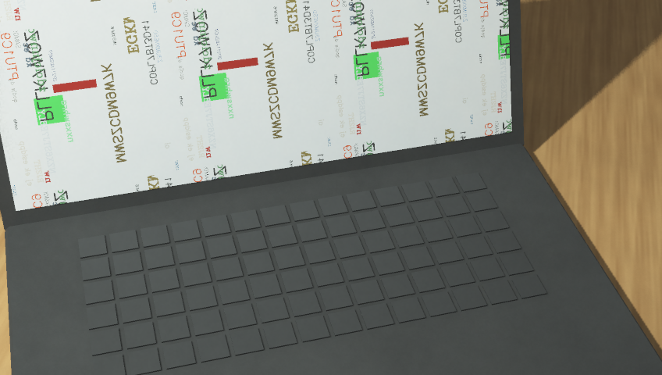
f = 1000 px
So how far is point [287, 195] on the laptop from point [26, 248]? 16.6 centimetres.
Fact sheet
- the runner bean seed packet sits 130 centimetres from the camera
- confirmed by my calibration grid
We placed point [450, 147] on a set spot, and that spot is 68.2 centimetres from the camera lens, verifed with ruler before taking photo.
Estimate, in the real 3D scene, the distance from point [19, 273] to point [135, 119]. 11.6 centimetres.
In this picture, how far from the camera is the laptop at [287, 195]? 64.9 centimetres.
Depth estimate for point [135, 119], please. 62.2 centimetres.
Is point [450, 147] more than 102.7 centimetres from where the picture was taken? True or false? False.
